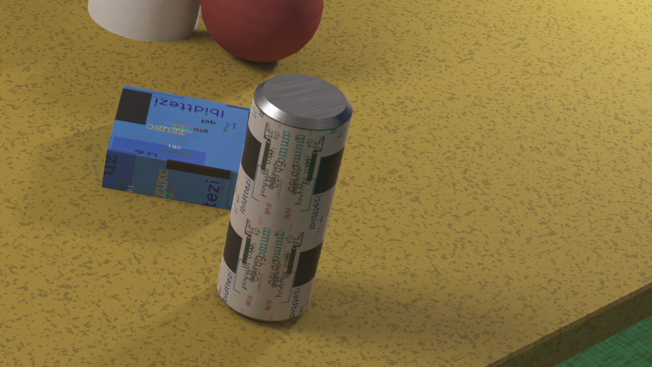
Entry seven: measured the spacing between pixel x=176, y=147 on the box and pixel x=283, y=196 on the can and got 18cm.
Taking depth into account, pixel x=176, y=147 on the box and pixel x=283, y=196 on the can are 18cm apart.
